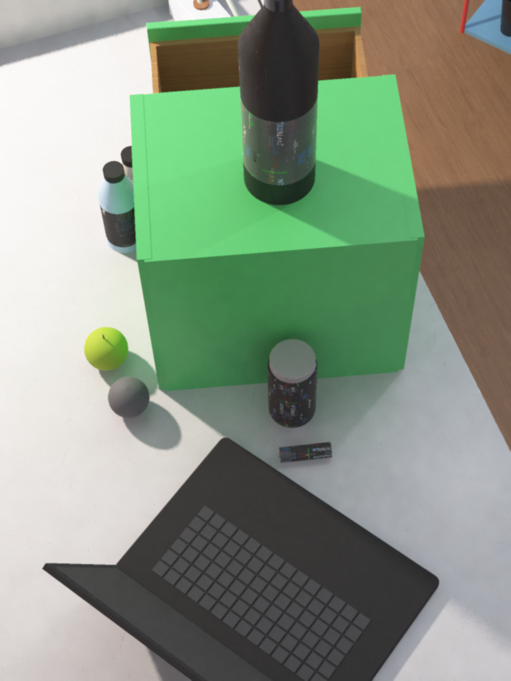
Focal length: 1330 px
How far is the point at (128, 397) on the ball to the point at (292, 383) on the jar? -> 23 centimeters
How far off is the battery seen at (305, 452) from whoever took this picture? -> 178 centimeters
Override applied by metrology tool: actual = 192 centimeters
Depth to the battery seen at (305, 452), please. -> 192 centimeters
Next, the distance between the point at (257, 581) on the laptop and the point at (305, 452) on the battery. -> 20 centimeters
